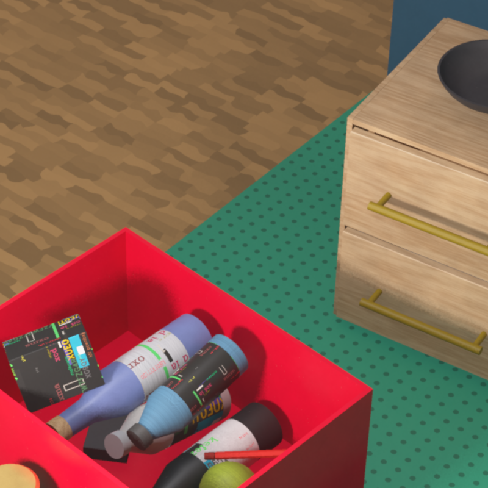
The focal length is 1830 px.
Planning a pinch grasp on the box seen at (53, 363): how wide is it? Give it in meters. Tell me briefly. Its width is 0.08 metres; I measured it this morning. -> 0.08 metres wide.
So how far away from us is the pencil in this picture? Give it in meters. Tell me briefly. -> Depth: 1.84 metres.
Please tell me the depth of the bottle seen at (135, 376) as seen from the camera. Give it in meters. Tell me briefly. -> Depth: 1.84 metres.
